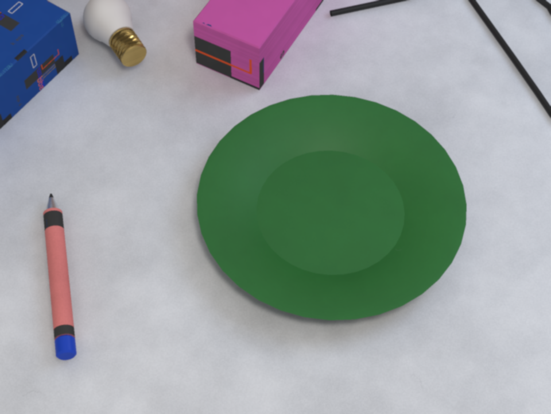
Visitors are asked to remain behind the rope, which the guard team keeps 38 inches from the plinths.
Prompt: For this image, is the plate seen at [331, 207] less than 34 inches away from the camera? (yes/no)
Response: Yes

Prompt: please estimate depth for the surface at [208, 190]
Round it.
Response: The z-distance from the camera to the surface at [208, 190] is 22 inches.

